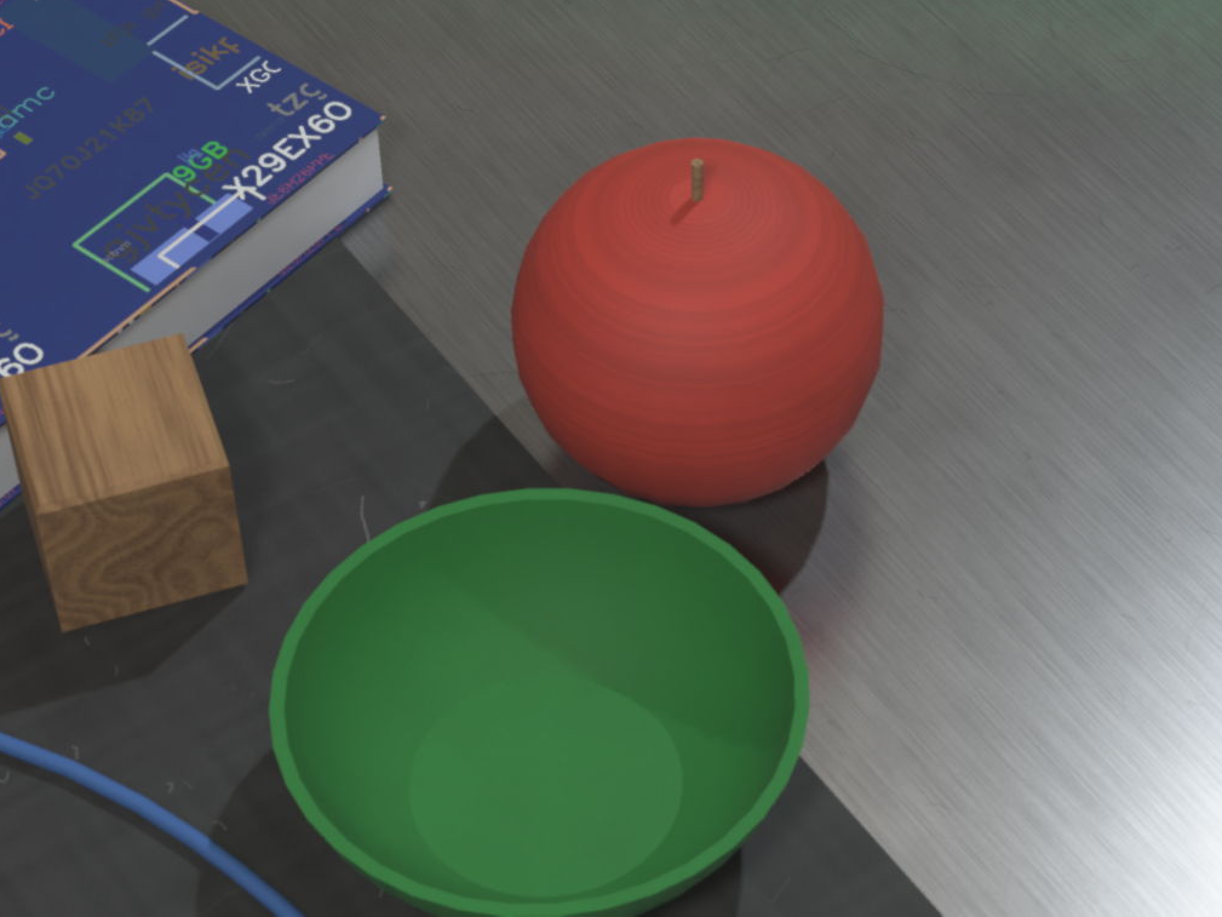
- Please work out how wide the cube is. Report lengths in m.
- Just about 0.043 m.
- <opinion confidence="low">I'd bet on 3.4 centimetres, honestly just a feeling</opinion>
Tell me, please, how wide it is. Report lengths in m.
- Something like 0.043 m.
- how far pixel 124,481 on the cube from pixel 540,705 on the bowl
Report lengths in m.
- Straight line: 0.101 m.
